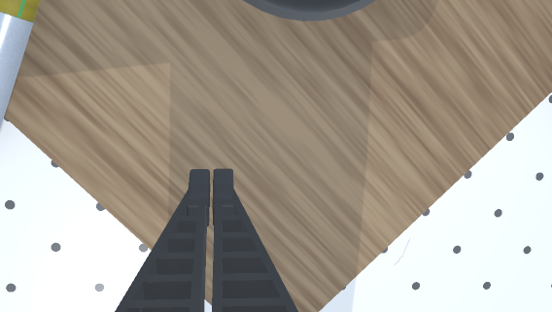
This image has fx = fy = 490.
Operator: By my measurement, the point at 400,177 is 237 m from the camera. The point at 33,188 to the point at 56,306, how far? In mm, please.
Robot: 55mm
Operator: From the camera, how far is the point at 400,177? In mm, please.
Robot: That 237 m doesn't fit this picture. I'd estimate 237mm.
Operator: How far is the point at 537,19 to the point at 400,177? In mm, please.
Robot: 94mm
